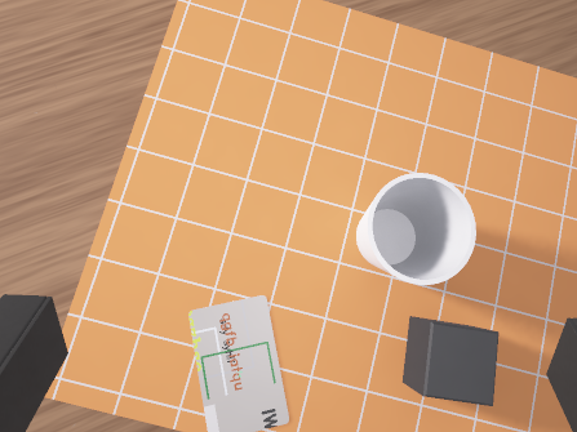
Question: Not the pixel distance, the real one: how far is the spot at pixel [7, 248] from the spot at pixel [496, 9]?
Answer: 410 mm

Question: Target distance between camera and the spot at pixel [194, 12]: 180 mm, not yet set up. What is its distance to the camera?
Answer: 383 mm

